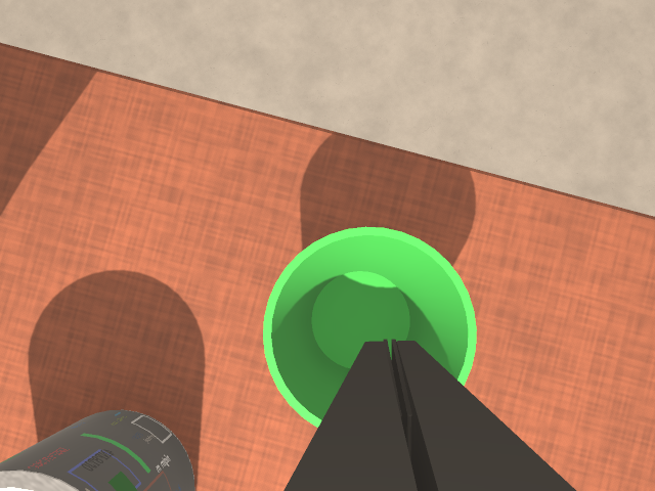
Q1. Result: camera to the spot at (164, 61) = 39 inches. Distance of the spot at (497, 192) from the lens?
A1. 11 inches.

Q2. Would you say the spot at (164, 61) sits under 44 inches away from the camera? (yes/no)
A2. Yes.

